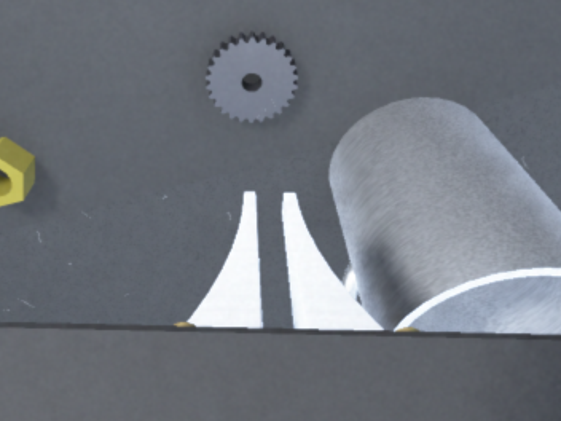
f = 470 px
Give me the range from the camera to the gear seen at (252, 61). That's 21.2 centimetres.
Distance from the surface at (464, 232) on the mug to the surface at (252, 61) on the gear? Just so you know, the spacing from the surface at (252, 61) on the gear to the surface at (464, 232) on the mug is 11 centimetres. 11 centimetres
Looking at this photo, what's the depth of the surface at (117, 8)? Depth: 19.2 centimetres.
